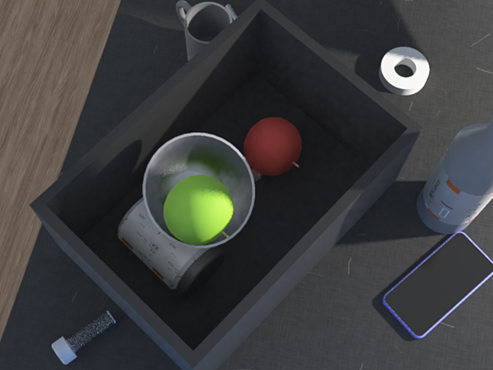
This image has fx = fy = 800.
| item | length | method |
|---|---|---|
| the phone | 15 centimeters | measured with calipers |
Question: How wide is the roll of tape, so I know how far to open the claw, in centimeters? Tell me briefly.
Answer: Measured across, the roll of tape comes to 6.9 centimeters.

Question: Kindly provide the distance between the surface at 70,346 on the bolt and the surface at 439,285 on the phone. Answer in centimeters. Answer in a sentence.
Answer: Between the surface at 70,346 on the bolt and the surface at 439,285 on the phone, the distance is 48.9 centimeters.

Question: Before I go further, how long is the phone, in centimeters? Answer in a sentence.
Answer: The overall length of the phone works out to 15 centimeters.

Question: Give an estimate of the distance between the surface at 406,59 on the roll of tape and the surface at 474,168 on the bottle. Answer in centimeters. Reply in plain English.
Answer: Straight-line distance, the surface at 406,59 on the roll of tape to the surface at 474,168 on the bottle: 31.6 centimeters.

